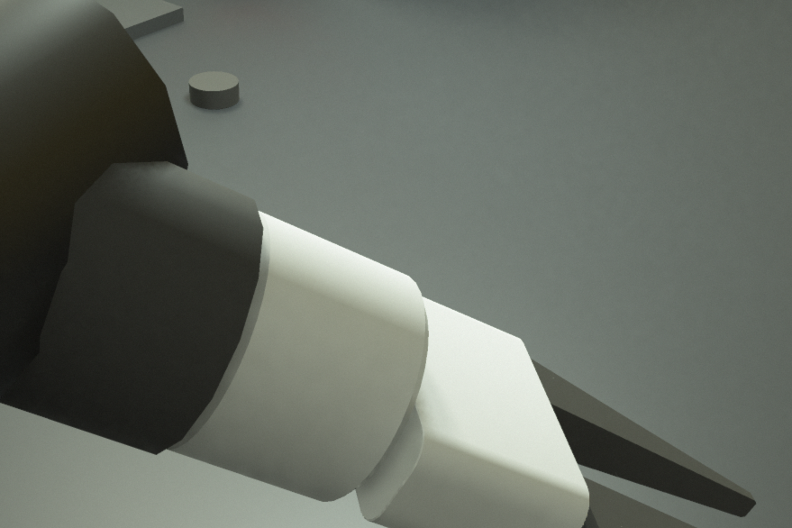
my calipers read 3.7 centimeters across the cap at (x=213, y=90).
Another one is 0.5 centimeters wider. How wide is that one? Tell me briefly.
That comes to 4.2 centimeters.
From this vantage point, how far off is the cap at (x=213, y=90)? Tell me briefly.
It's 113.2 centimeters away.
